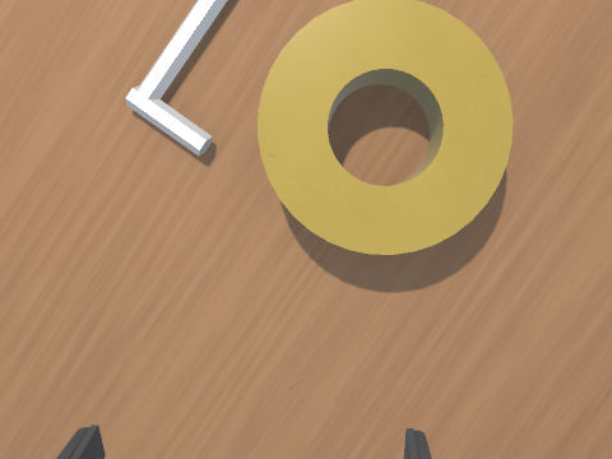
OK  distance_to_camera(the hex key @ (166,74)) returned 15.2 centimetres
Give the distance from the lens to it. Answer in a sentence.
The distance between the lens and the hex key @ (166,74) is 15.2 centimetres.

